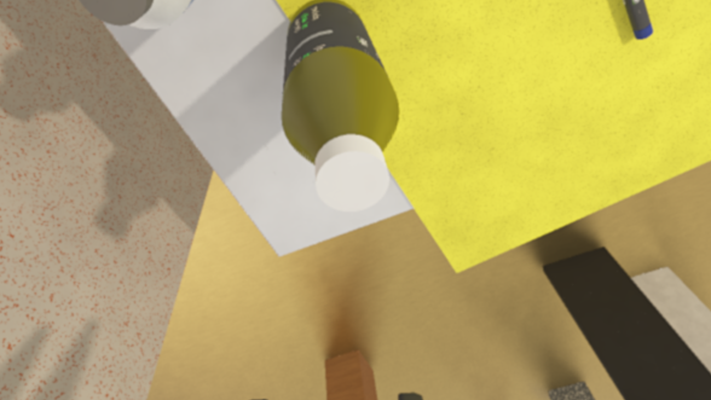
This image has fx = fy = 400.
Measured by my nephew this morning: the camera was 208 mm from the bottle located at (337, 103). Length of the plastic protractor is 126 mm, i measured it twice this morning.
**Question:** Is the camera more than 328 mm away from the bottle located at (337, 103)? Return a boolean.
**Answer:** false

